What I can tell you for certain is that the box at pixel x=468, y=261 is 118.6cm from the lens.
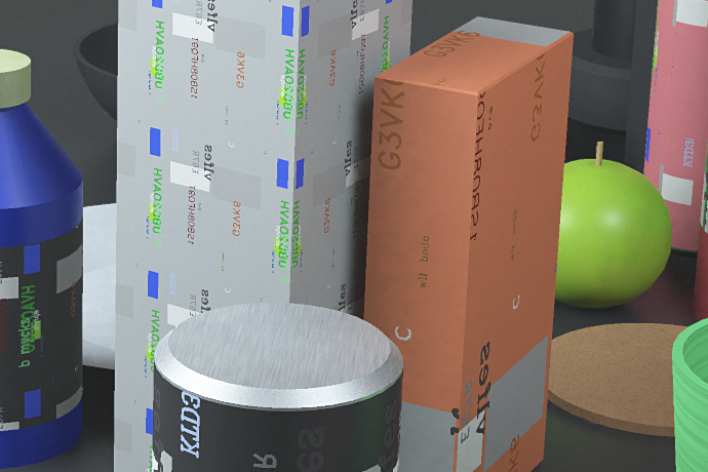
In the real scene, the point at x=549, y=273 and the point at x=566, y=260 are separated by 20.5cm, point to point.
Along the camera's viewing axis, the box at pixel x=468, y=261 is 118.6cm out.
